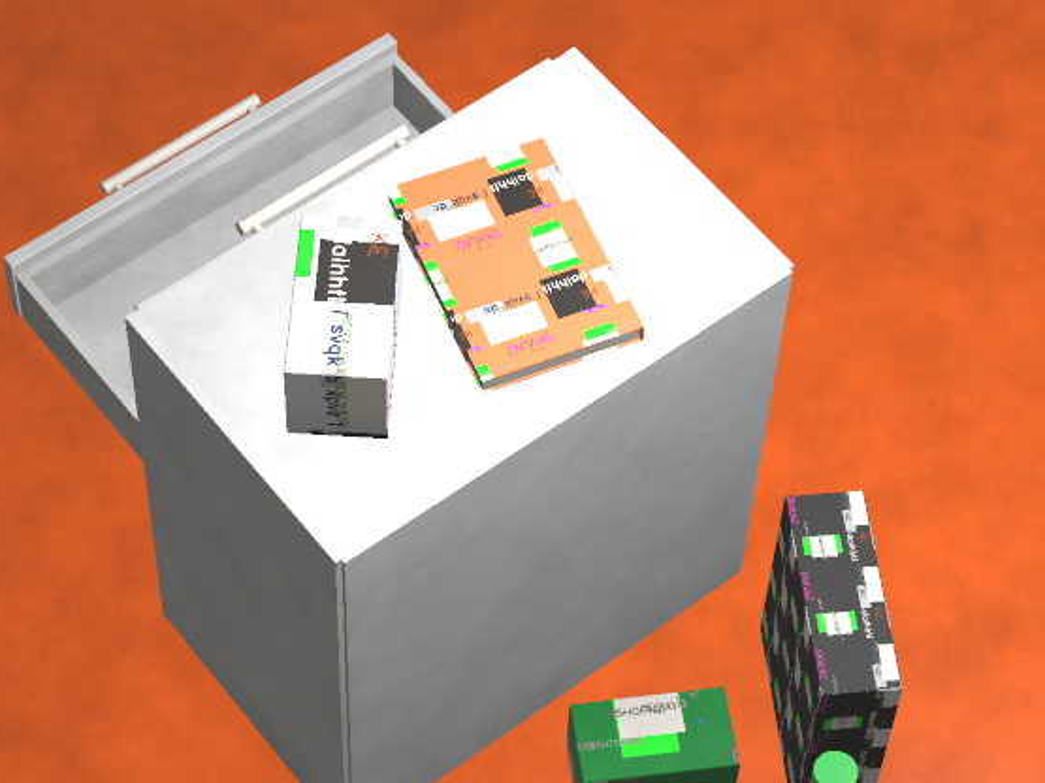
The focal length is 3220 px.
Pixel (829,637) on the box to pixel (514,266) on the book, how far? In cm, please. 37 cm
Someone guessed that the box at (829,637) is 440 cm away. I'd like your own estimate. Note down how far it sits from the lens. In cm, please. 234 cm
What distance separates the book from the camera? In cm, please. 223 cm
